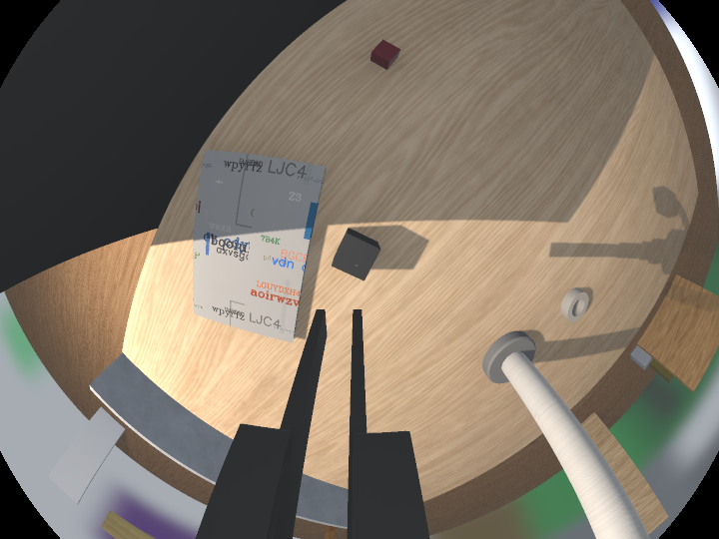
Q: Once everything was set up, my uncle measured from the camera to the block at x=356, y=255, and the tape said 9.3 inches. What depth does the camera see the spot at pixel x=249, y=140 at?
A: The depth is 9 inches.
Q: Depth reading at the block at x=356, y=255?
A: 9.3 inches.
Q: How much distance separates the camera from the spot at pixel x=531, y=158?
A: The depth is 9.3 inches.
